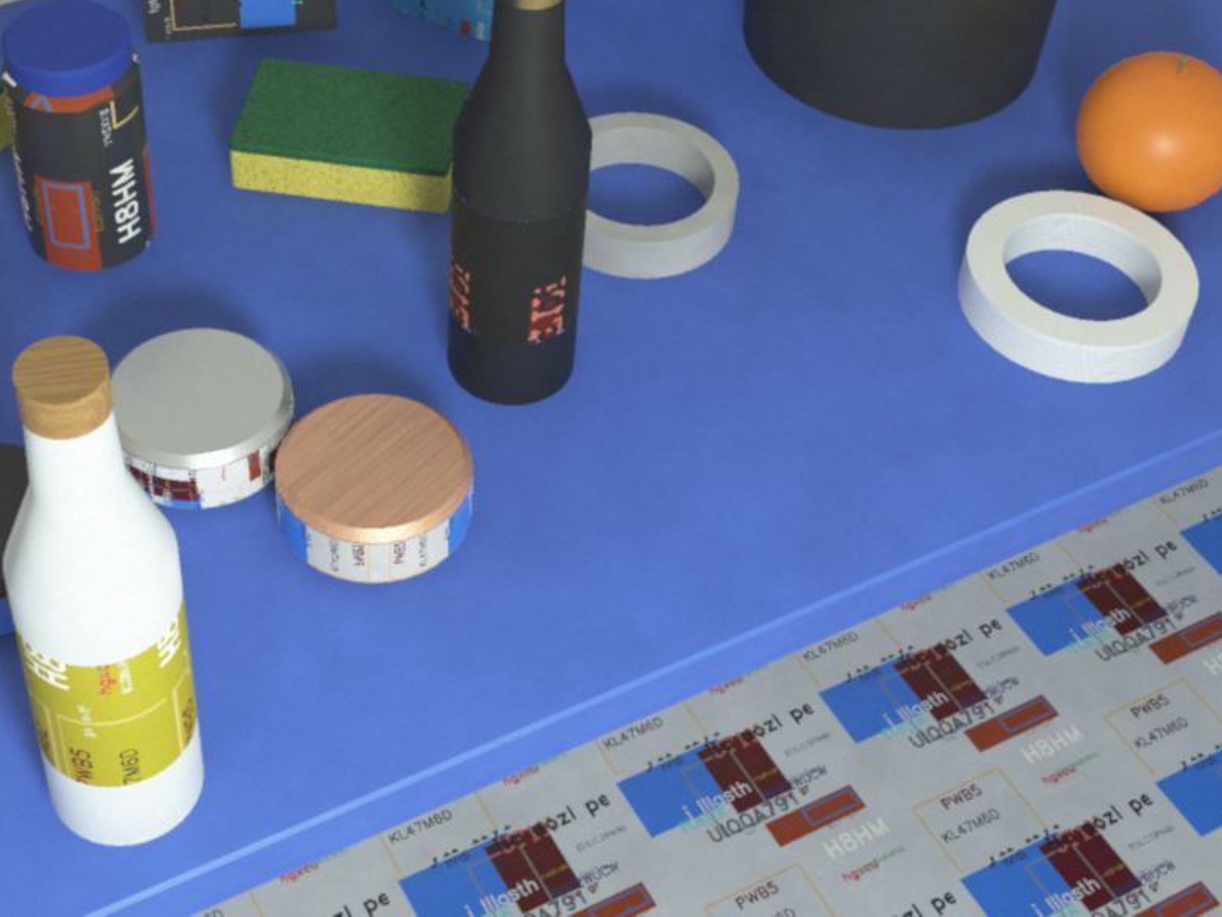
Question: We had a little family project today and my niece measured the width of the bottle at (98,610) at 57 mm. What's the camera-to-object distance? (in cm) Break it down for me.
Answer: Actual size: about 5.7 cm, as given
Opposite edges: (9, 602), (179, 578)
Apparent size = sqrt((179 - 9)^2 + (602 - 578)^2) = 172 px
Focal length: about 2110 px
Depth = focal length * actual size / apparent size = 2110 * 5.7 / 172 = 69.9 cm
